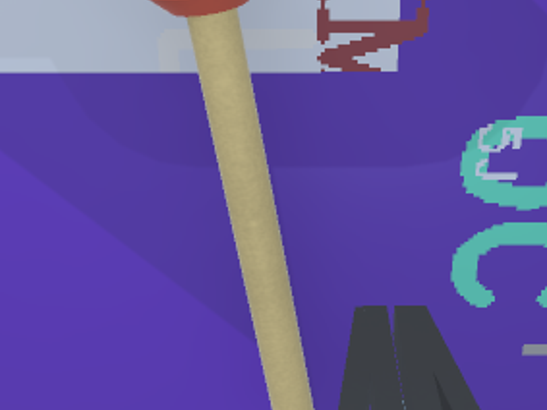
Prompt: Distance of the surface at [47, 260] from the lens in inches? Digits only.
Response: 5.2

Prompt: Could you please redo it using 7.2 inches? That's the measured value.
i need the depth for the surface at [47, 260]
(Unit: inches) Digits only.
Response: 7.2

